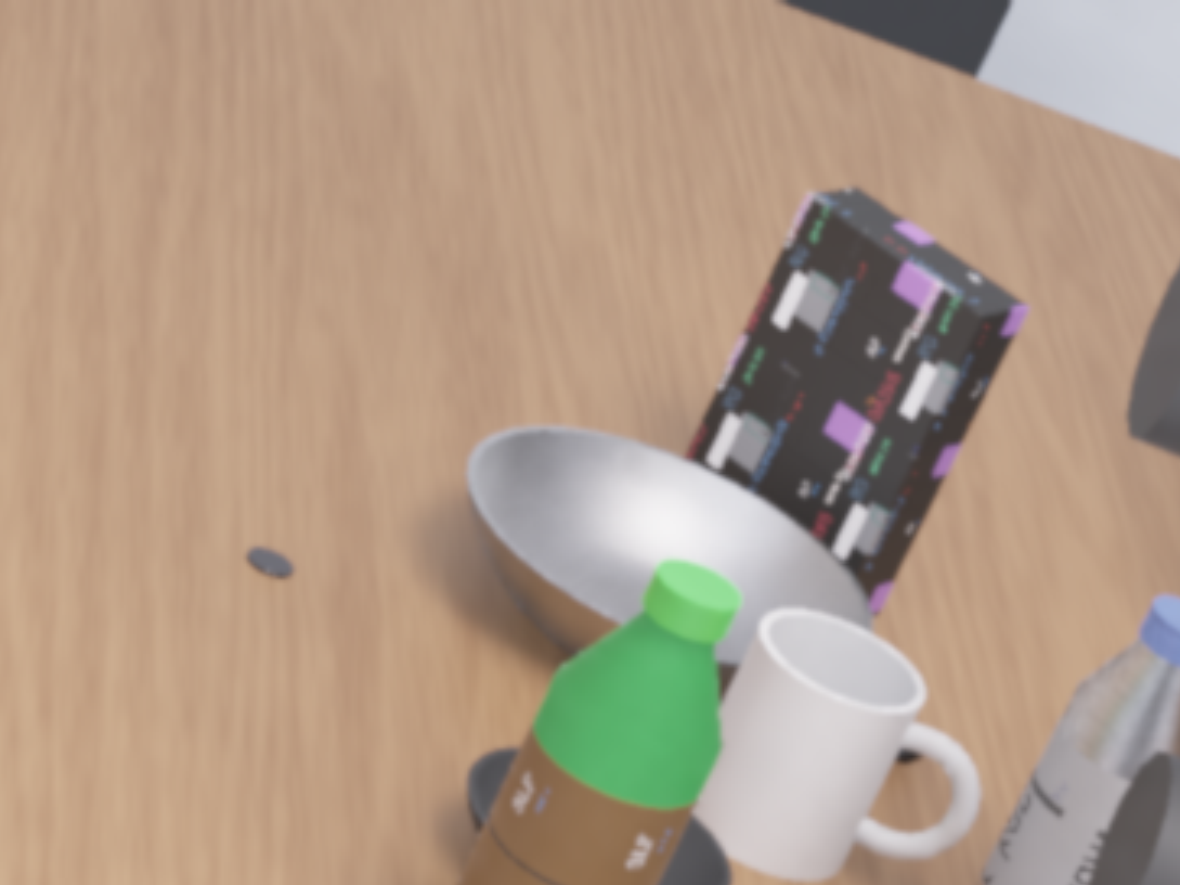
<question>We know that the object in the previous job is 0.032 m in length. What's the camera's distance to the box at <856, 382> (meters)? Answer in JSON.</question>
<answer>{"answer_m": 2.1}</answer>
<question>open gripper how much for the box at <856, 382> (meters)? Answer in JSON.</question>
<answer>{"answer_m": 0.1}</answer>
